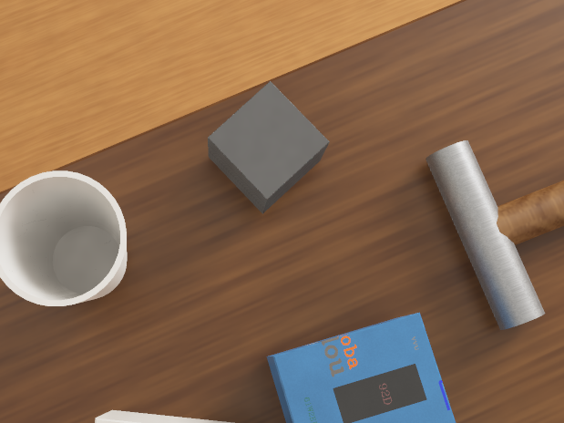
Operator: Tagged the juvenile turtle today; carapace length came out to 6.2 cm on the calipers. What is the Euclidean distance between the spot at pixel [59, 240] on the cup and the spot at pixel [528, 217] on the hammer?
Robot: That's roughly 27.6 cm.
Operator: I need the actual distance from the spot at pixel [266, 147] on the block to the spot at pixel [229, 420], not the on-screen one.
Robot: About 16.1 cm.
